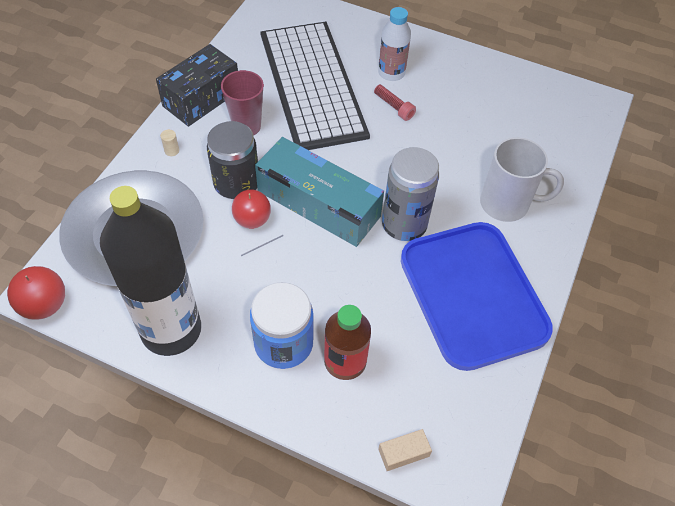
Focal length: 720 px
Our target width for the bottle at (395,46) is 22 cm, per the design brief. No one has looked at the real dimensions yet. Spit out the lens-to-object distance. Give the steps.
Physical size: about 5.0 cm
Opposite edges: (380, 42), (409, 45)
Size in pixels = sqrt((409 - 380)^2 + (45 - 42)^2) = 29 px
Distance = focal length * physical size / size in pixels = 720 * 5.0 / 29 = 124.1 cm
